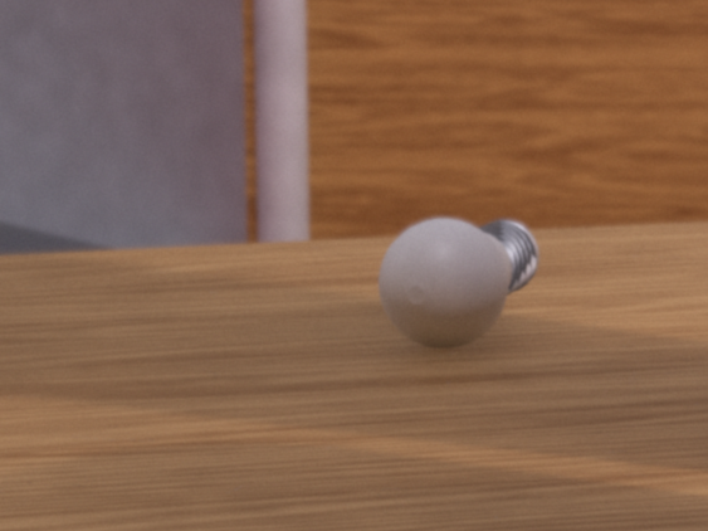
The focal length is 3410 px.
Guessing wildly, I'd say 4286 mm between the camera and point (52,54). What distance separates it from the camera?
approximately 5374 mm
